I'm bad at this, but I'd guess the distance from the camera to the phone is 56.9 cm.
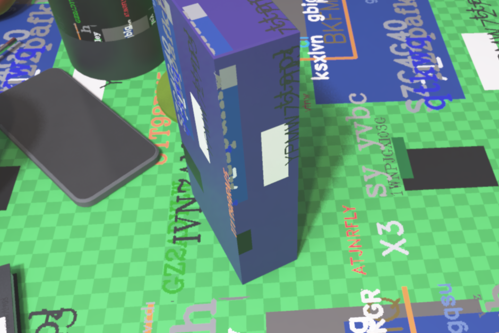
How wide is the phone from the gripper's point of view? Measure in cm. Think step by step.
Depth ≈ 43.3 cm
Endpoints: (37, 166), (101, 101)
Size in pixels = √((101 − 37)² + (166 − 101)²) = 91 px
Focal length ≈ 580 px
Physical size = depth × size in pixels ÷ focal length = 43.3 × 91 ÷ 580 = 6.8 cm
